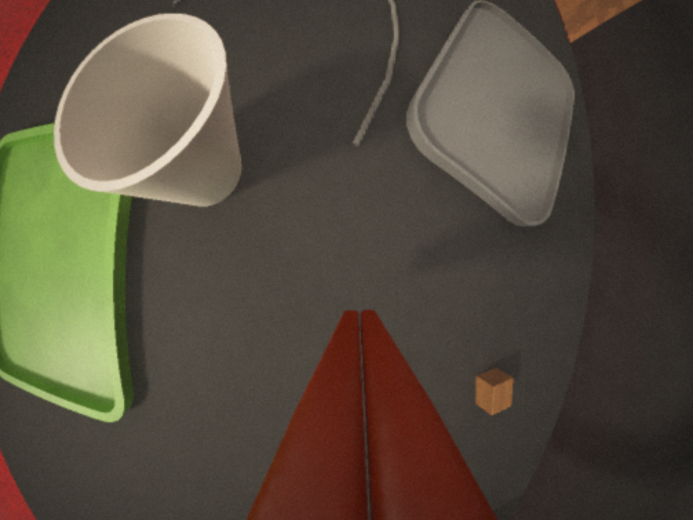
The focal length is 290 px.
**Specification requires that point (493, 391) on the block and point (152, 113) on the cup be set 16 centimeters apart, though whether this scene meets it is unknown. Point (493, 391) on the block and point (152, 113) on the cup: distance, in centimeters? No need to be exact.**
28 centimeters

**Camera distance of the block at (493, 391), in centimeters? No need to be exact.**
19 centimeters

